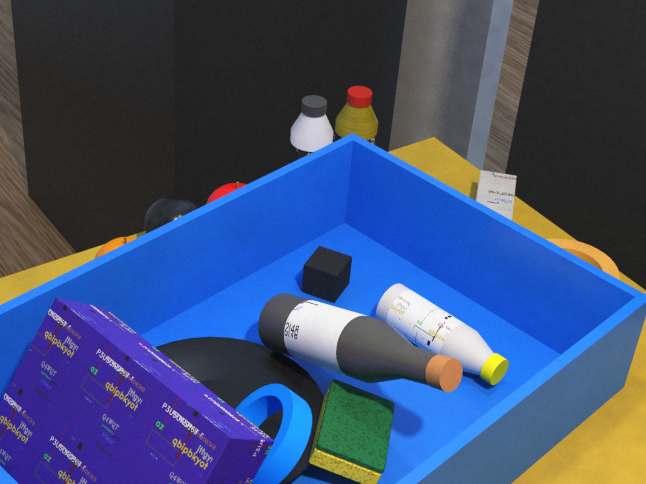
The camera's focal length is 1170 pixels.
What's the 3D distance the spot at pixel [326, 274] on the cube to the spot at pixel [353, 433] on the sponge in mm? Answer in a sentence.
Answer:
My estimate is 246 mm.
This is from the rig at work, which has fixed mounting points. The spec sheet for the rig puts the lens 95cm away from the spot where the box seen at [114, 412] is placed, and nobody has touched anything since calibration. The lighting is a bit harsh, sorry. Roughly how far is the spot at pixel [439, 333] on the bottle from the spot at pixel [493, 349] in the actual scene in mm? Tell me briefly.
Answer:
Straight line: 81 mm.
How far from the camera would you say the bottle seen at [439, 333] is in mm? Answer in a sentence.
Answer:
It's 1210 mm away.
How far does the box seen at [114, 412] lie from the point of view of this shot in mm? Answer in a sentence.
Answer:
The camera is 950 mm from the box seen at [114, 412].
